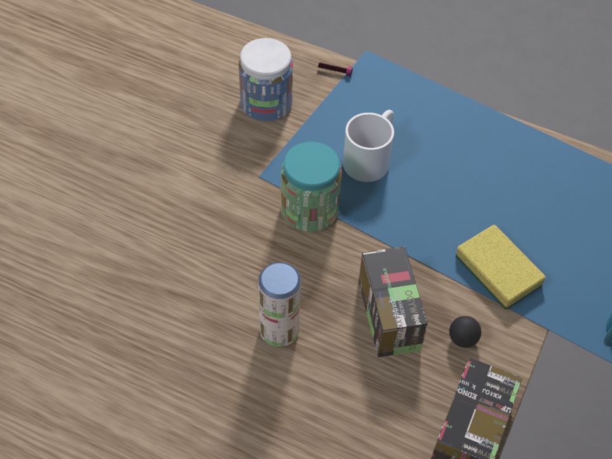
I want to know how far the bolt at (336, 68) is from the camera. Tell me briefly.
About 1590 millimeters from the camera.
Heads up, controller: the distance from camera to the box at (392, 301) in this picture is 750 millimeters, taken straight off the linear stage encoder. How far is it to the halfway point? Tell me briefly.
That would be 375 millimeters.
